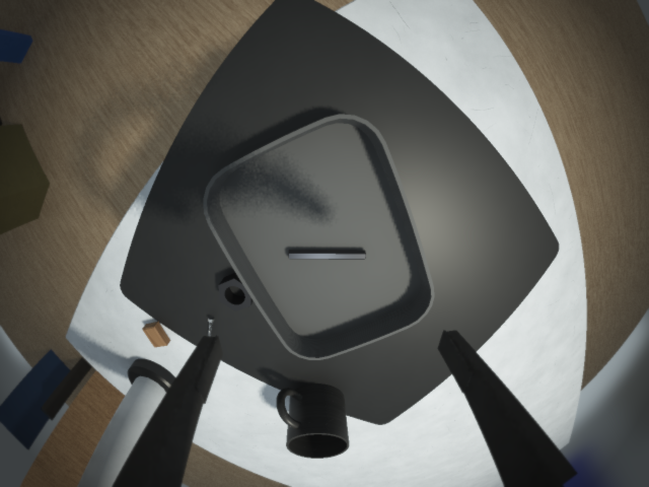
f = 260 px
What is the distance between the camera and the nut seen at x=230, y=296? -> roughly 9.7 inches
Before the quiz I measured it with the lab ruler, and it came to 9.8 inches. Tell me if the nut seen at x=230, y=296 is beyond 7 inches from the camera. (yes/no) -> yes
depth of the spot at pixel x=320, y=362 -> roughly 11.5 inches
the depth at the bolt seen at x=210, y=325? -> roughly 10.4 inches
